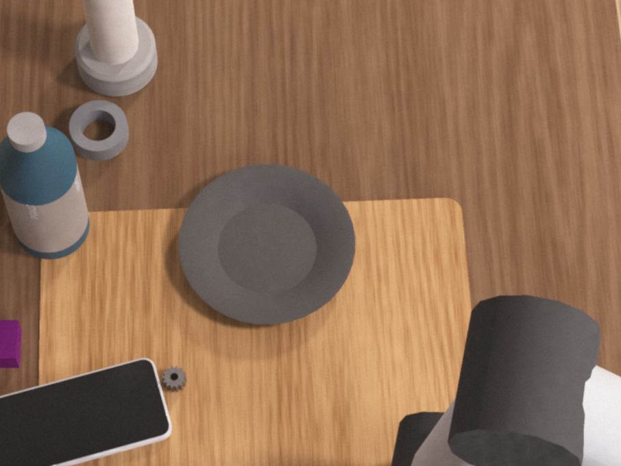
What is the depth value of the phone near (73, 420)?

1.54 meters.

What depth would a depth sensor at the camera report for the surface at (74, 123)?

1.65 meters.

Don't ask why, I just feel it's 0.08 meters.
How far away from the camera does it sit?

1.65 meters.

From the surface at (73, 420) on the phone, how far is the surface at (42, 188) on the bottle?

0.2 meters.

